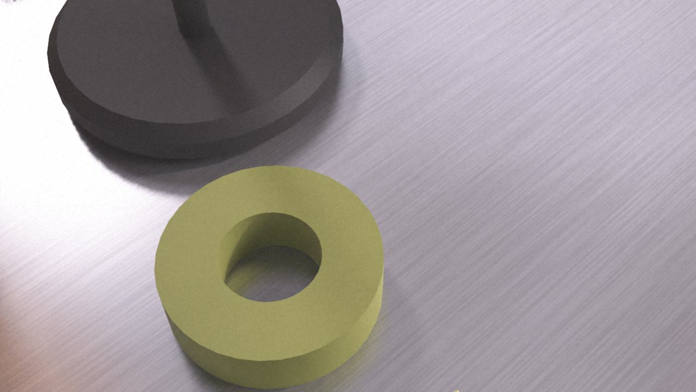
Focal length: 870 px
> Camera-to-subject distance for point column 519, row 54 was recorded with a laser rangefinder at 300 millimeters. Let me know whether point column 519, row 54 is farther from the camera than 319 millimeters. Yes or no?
No.
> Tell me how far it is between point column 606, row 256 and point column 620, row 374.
Straight line: 37 millimeters.
